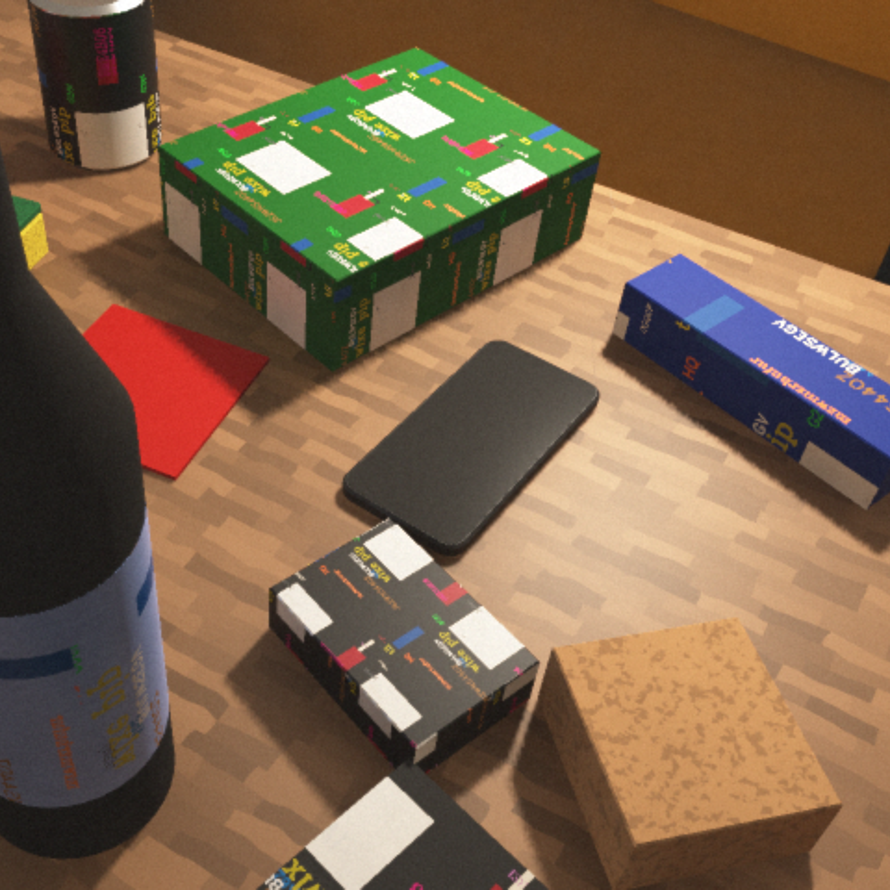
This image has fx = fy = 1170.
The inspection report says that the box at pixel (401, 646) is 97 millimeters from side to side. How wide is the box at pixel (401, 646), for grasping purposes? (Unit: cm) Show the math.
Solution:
True size ≈ 9.7 cm (given)
No estimate is needed, so the answer is 9.7 cm.
